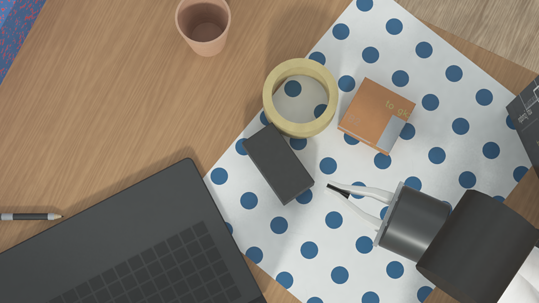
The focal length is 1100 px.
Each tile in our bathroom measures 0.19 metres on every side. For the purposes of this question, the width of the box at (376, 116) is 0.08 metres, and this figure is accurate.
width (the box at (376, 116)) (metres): 0.08
